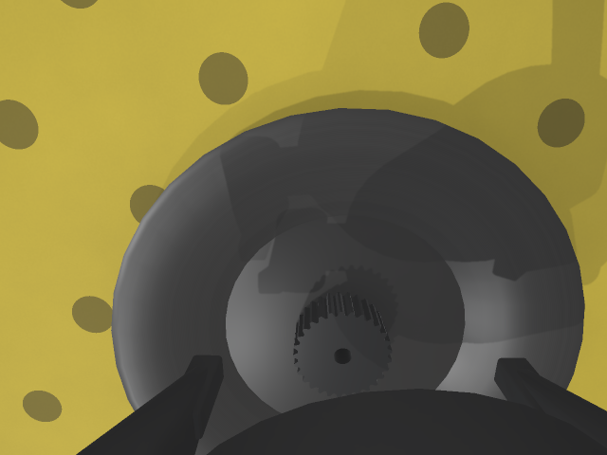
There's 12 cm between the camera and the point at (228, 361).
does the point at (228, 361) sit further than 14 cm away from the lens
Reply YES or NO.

NO.

